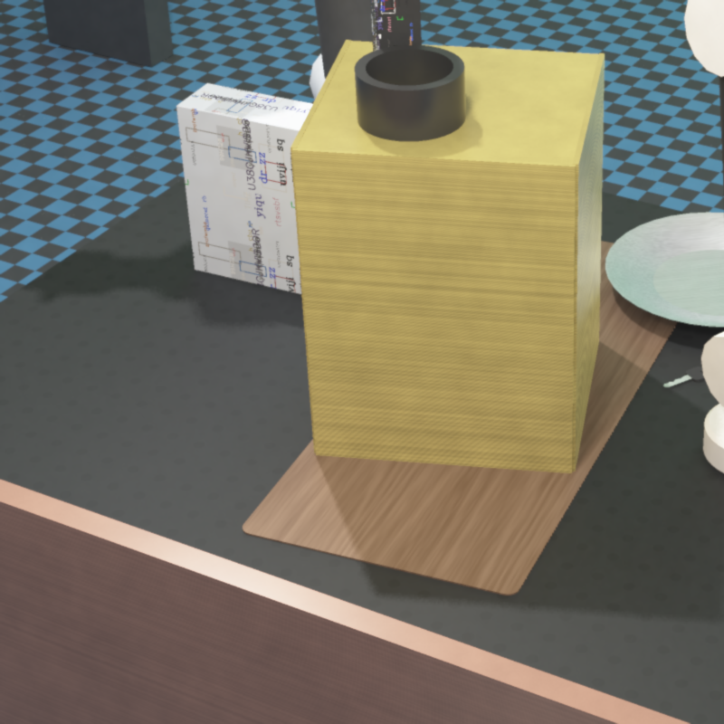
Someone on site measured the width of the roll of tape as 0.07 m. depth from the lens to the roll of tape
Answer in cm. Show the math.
Physical span = 7.0 cm, as given
Opposite edges: (356, 94), (464, 91)
Span in the image = √((464 - 356)² + (94 - 91)²) = 108 px
Focal length ≈ 1950 px
Distance from the camera = focal length × physical span / span in the image = 1950 × 7.0 / 108 = 126.4 cm
